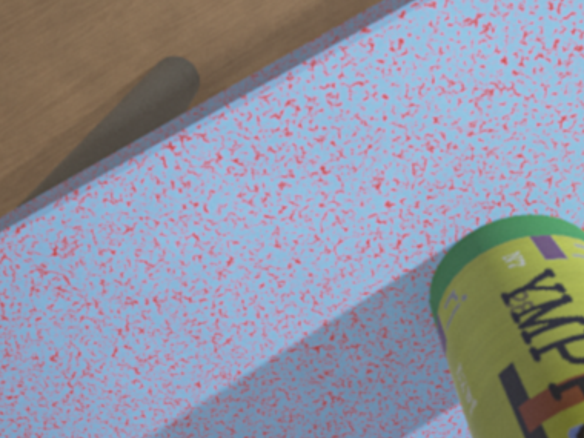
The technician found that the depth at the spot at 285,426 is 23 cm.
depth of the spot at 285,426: 23 cm
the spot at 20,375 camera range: 22 cm
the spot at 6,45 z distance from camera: 94 cm
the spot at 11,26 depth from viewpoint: 93 cm
